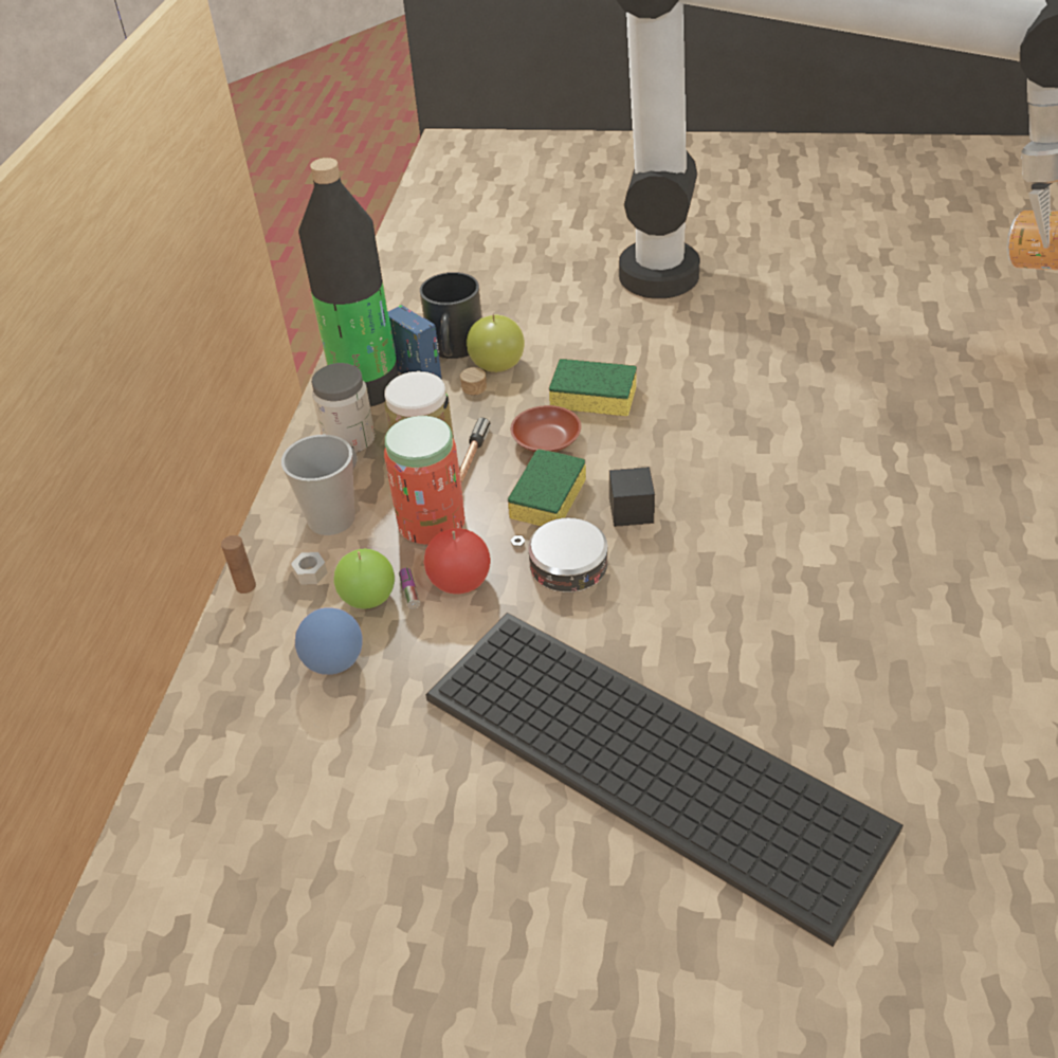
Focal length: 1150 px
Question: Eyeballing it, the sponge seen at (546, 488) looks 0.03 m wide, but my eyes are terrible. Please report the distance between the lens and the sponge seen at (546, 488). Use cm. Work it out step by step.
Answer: Physical size ≈ 6.7 cm
Edge pixels: (522, 475), (572, 502)
Apparent size = sqrt((572 - 522)^2 + (502 - 475)^2) = 57 px
Distance from the camera = focal length * physical size / apparent size = 1150 * 6.7 / 57 = 135.2 cm
